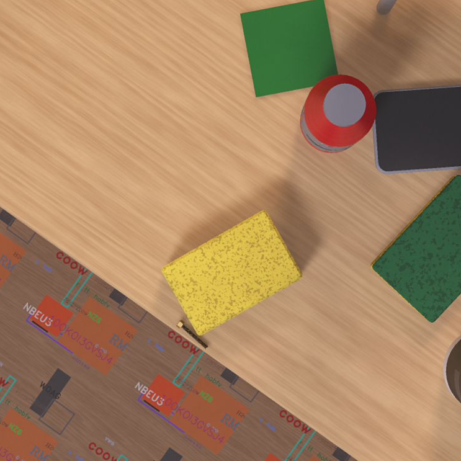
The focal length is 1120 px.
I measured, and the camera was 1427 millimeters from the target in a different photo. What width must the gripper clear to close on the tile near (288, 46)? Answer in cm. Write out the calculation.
Distance: about 94.7 cm
Endpoints: (248, 55), (330, 39)
Apparent size = sqrt((330 - 248)^2 + (55 - 39)^2) = 84 px
Physical size = distance * apparent size / focal length = 94.7 * 84 / 1120 = 7.1 cm
